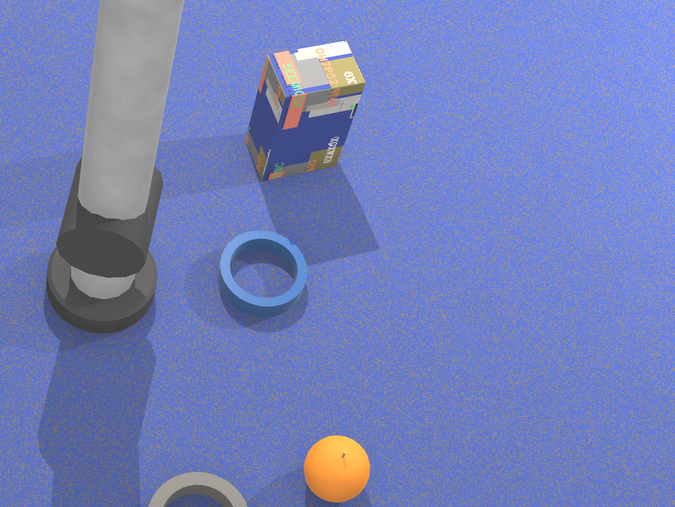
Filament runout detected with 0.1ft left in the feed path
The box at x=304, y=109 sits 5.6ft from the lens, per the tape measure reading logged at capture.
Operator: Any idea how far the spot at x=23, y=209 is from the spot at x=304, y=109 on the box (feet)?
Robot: 1.1ft
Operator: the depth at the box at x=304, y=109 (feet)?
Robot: 5.6ft
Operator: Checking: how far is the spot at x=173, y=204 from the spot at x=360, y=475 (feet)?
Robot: 1.3ft
